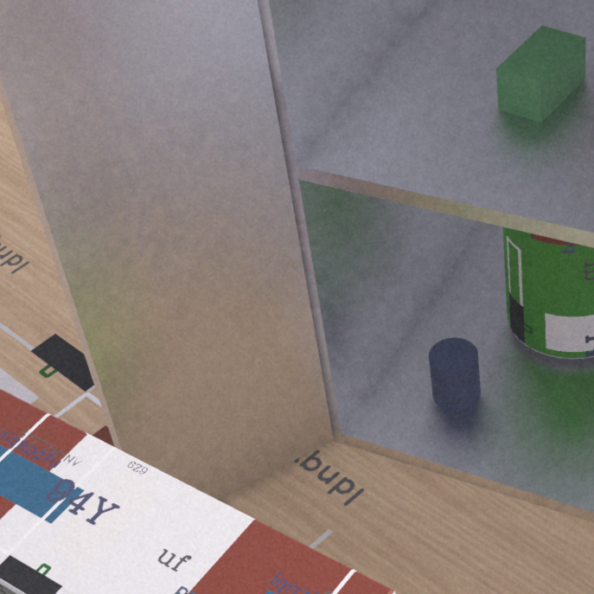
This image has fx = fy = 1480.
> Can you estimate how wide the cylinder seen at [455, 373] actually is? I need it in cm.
Looks like 2.5cm.
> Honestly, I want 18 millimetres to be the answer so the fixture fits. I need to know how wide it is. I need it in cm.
My estimate is 2.5cm.
